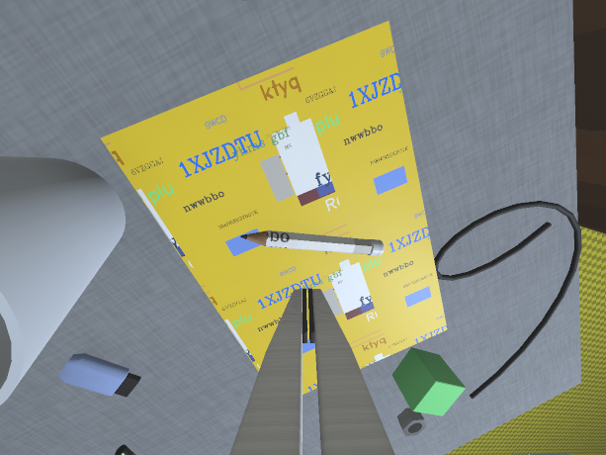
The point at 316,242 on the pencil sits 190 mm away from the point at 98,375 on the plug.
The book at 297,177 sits 153 mm from the camera.
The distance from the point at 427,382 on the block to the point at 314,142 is 224 mm.
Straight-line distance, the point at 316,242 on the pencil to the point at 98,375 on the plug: 190 mm.
